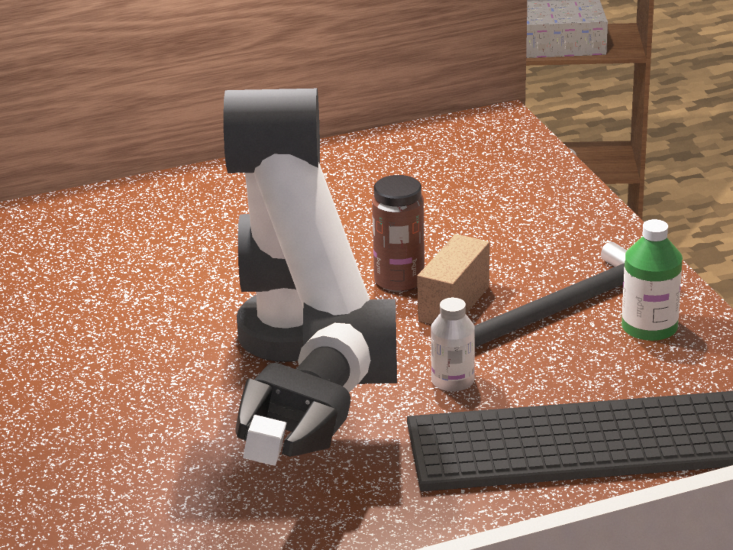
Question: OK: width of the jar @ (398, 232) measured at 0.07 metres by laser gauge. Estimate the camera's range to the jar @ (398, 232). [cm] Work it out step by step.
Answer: True span = 7.0 cm (your figure)
Edges: (372, 234), (423, 232)
Span in the image = √((423 − 372)² + (234 − 232)²) = 51 px
Focal length ≈ 1970 px
Depth = focal length × true span / span in the image = 1970 × 7.0 / 51 = 270.4 cm
